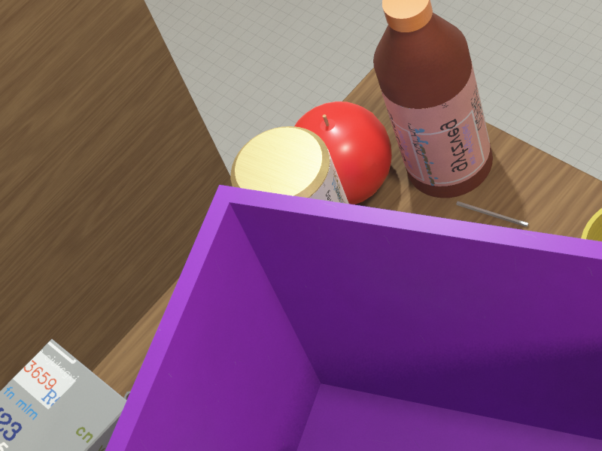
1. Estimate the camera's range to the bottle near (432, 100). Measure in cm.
92.2
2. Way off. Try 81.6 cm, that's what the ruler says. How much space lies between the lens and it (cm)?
81.6
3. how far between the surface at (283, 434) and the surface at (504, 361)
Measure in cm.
13.9
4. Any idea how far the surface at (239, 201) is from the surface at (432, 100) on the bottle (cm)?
17.8
